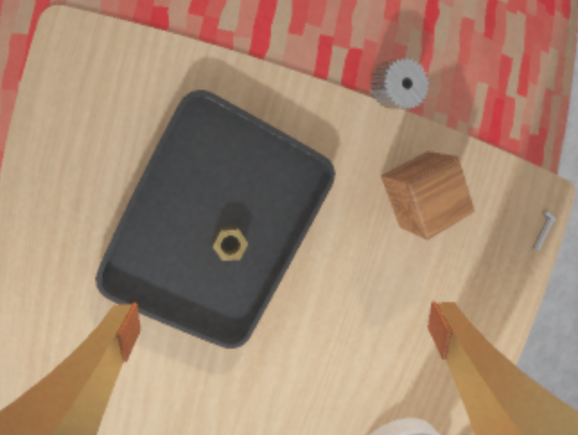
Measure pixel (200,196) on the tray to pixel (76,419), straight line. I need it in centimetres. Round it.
20
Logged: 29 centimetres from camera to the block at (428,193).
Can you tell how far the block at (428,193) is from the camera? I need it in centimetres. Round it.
29
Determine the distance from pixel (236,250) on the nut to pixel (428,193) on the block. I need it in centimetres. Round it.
13
